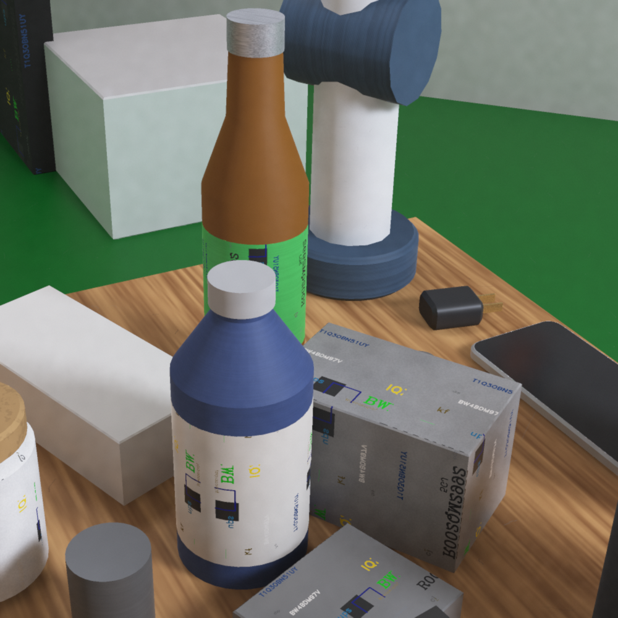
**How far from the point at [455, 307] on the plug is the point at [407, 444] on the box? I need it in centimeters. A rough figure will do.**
23 centimetres

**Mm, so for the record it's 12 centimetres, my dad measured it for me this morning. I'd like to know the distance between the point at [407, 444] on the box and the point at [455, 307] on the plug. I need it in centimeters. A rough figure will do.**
12 centimetres

